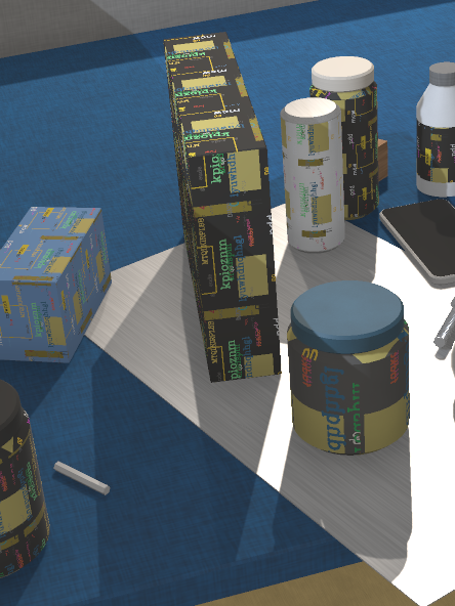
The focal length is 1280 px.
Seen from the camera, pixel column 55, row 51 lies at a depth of 172.3 centimeters.
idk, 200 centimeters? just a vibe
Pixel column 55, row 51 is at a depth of 172.3 centimeters.
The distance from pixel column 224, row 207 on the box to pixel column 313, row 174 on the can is 21.9 centimeters.
